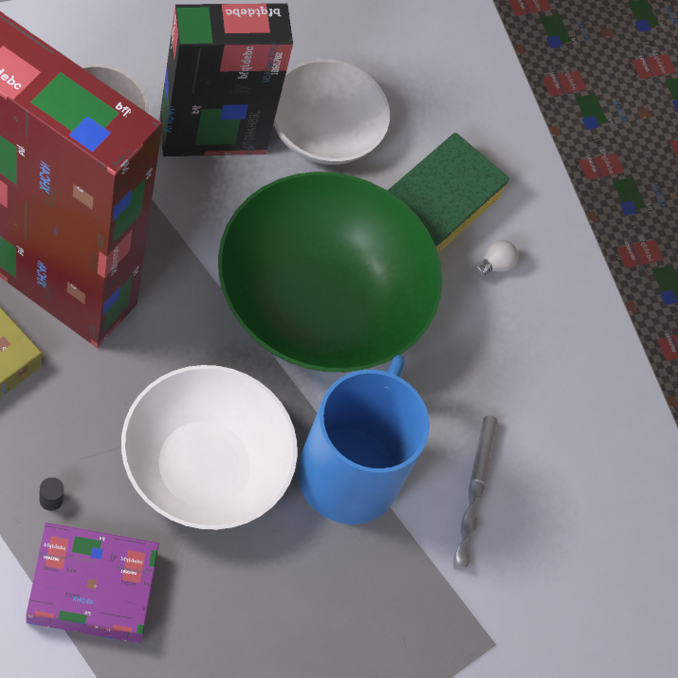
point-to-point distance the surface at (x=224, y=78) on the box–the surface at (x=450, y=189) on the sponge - 22 centimetres.
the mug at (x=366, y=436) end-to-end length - 13 centimetres.
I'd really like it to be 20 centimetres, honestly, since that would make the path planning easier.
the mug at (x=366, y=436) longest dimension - 13 centimetres.
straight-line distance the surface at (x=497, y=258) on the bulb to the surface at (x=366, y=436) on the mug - 19 centimetres.
